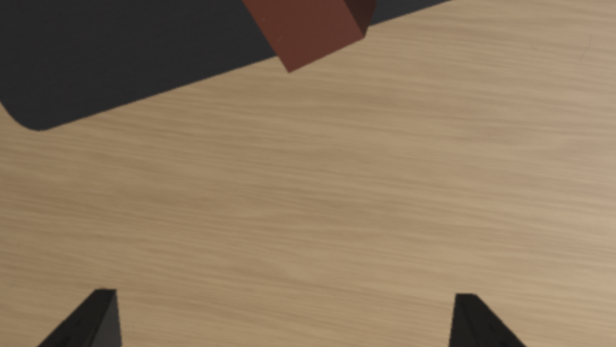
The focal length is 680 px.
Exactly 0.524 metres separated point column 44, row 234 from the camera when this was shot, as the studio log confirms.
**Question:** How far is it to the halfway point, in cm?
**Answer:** Going by the figure you gave, it's 26.2 cm.

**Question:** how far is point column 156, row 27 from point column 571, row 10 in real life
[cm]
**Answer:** It comes to 22.3 cm.

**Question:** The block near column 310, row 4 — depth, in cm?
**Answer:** The depth is 32.1 cm.

